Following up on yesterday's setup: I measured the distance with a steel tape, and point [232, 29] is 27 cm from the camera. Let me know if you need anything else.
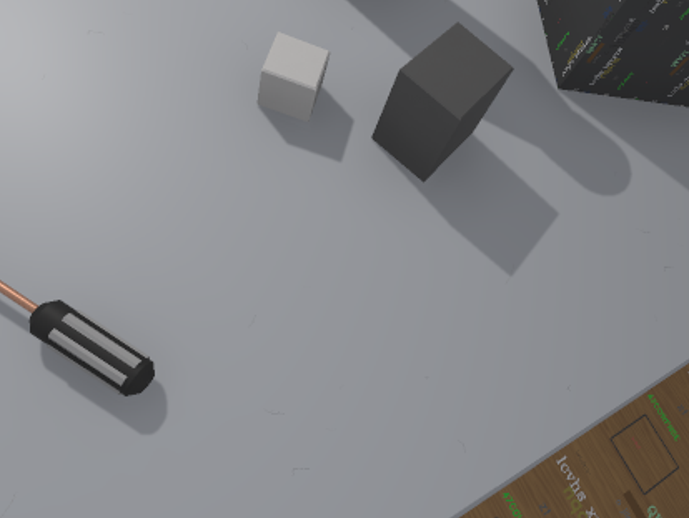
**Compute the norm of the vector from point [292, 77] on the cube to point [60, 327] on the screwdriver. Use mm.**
about 118 mm

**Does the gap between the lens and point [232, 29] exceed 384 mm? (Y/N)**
N

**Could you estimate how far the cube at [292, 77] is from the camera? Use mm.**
about 239 mm

